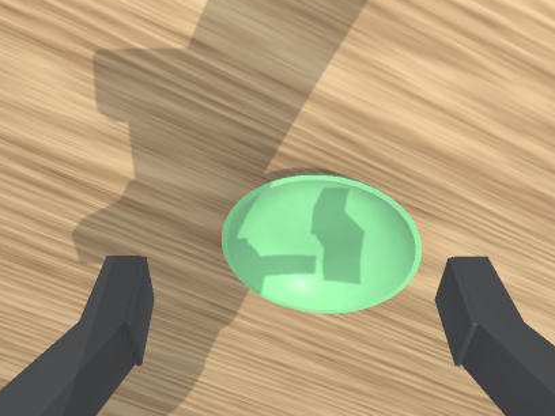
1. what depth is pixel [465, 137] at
roughly 9.8 inches
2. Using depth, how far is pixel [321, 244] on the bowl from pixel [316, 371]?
roughly 5.4 inches
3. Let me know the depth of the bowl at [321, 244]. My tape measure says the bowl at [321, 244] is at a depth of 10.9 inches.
10.9 inches
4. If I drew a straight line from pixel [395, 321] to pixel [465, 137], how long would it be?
roughly 5.2 inches
